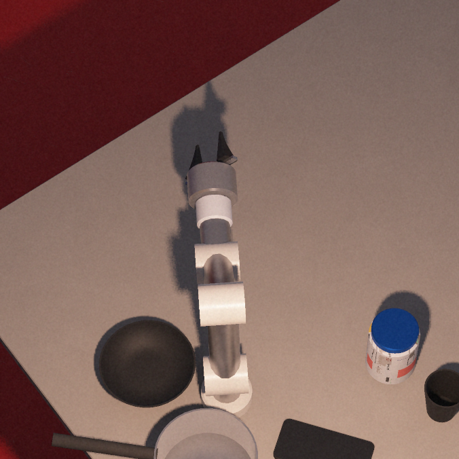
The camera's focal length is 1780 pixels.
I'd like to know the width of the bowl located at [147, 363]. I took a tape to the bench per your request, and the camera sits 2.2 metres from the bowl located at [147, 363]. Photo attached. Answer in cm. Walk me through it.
Depth = 220.0 cm, as given
Edge pixels: (99, 367), (195, 360)
Size in the image = √((195 − 99)² + (367 − 360)²) = 96 px
Physical size = depth × size in the image ÷ focal length = 220.0 × 96 ÷ 1780 = 11.9 cm
